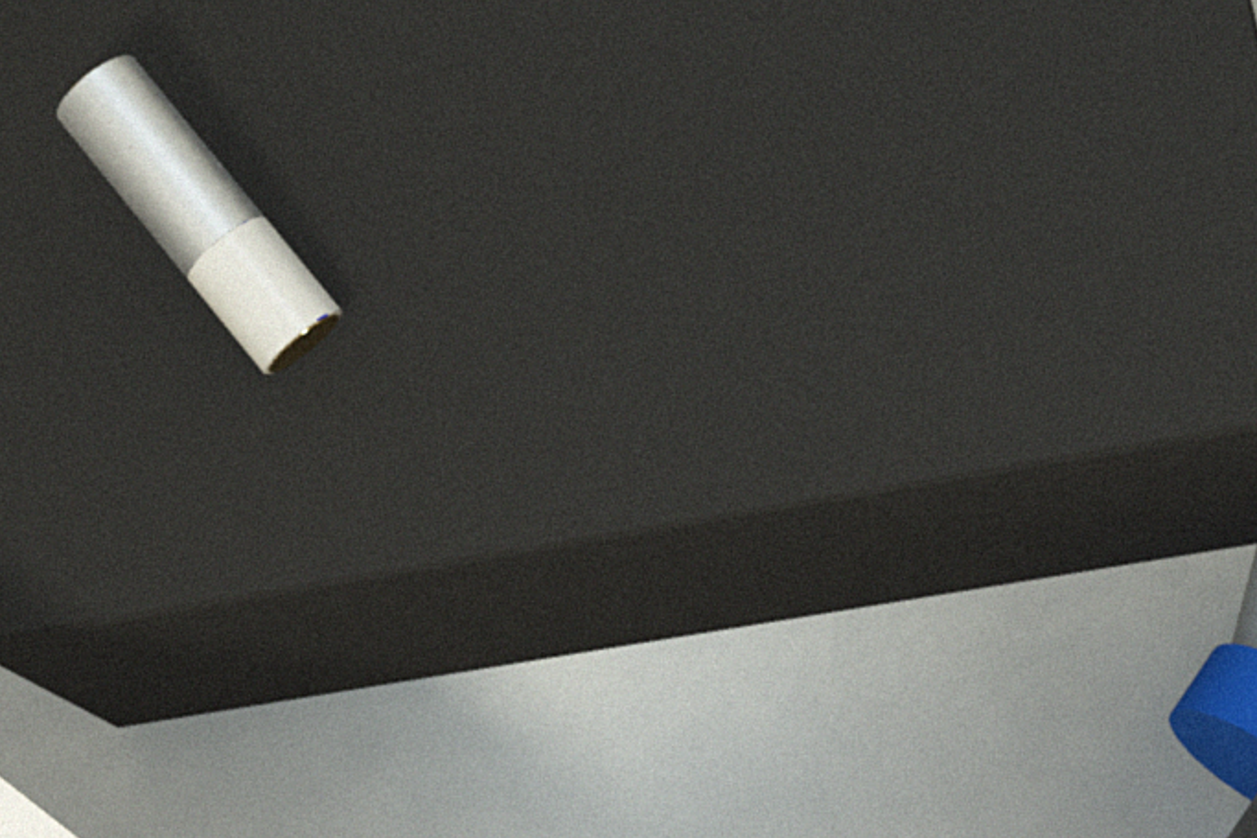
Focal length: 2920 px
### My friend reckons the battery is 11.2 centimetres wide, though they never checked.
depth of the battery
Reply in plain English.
Looks like 41.8 centimetres.

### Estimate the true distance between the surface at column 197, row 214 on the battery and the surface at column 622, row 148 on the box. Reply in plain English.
approx 6.3 centimetres

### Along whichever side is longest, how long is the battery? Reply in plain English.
5.1 centimetres or so.

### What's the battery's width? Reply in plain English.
Just about 1.4 centimetres.

